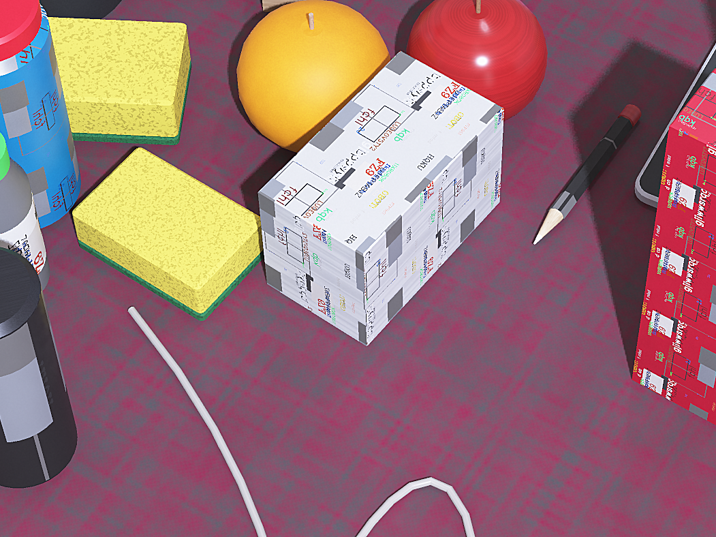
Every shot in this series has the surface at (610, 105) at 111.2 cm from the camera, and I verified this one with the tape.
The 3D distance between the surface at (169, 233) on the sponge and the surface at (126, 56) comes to 11.5 cm.
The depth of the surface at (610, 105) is 111.2 cm.
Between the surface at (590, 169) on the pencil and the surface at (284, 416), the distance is 20.8 cm.
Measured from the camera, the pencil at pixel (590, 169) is 107.5 cm away.
